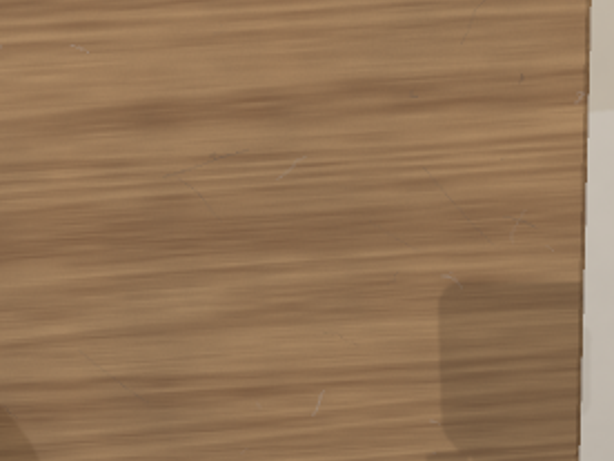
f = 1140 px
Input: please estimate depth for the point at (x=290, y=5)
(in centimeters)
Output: The point at (x=290, y=5) sits about 35.2 cm away.
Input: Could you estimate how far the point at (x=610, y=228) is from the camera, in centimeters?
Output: Roughly 137.4 cm.
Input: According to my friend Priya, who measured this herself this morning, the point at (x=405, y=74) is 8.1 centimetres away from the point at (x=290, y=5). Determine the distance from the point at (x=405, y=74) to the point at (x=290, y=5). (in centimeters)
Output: According to the information above, 8.1 cm.
